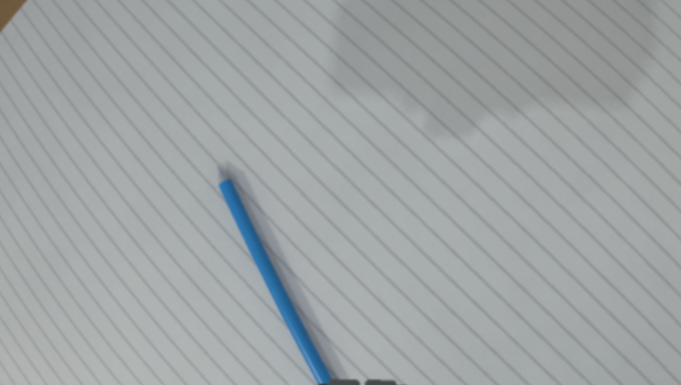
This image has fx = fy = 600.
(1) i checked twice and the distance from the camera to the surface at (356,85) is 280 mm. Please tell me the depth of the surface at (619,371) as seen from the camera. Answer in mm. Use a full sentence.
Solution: Seen from the camera, the surface at (619,371) lies at a depth of 238 mm.
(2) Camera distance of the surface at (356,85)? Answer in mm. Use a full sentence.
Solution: The surface at (356,85) has a depth from the camera of 280 mm.
